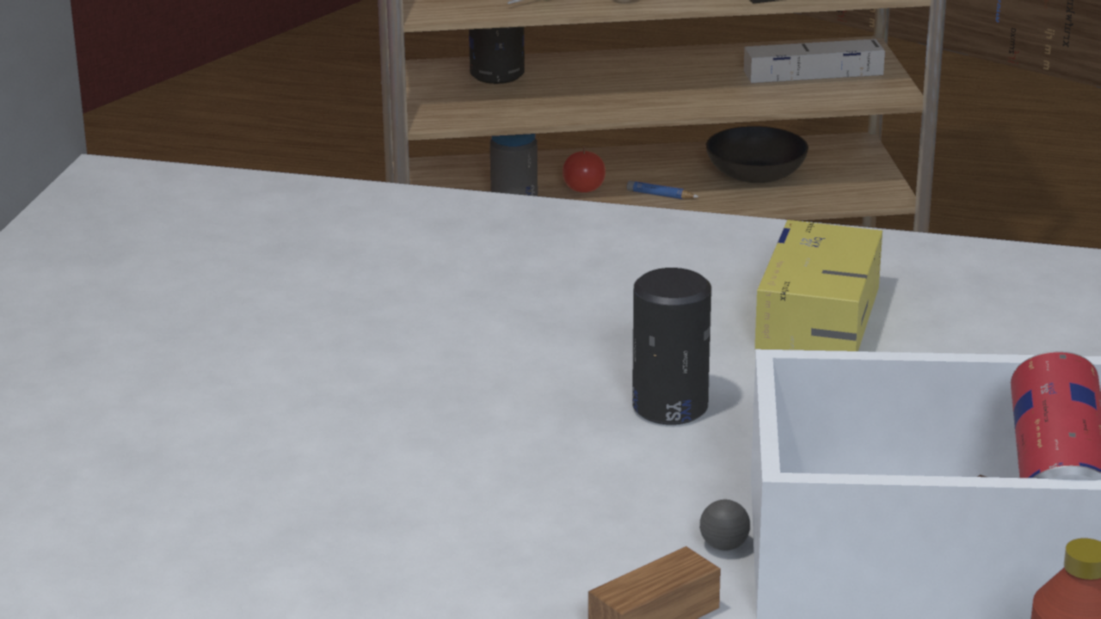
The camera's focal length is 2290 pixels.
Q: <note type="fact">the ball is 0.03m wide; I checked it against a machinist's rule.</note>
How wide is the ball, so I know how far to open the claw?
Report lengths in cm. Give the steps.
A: Actual span ≈ 3.0 cm (as stated)
So the width is 3.0 cm.
